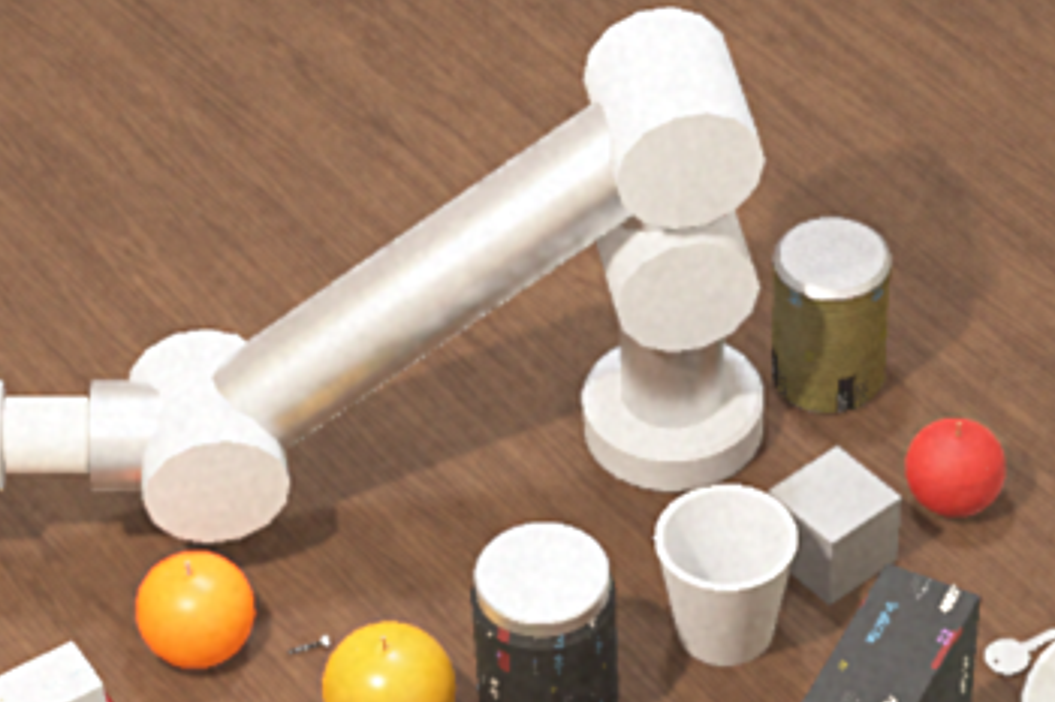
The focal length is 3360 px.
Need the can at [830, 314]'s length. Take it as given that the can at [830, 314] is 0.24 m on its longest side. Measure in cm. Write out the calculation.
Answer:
Real span = 24.0 cm (from the question)
No estimate is needed, so the answer is 24.0 cm.
